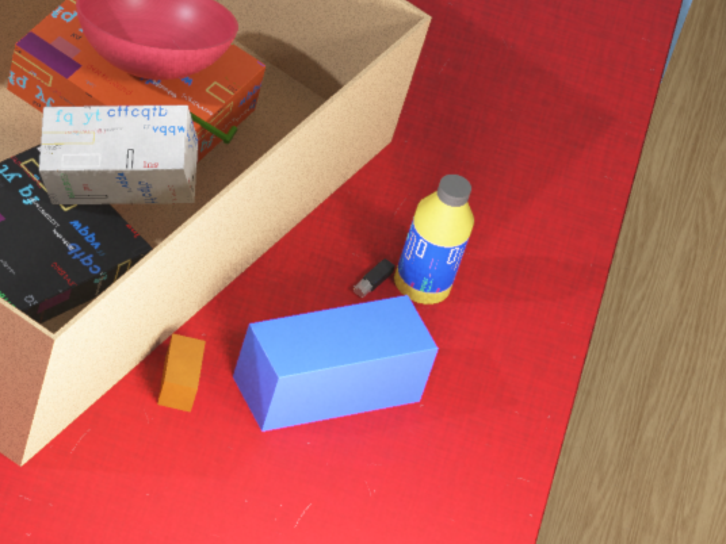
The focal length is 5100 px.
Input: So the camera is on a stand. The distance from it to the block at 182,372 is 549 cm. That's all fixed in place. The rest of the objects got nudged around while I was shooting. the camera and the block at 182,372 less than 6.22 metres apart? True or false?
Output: True
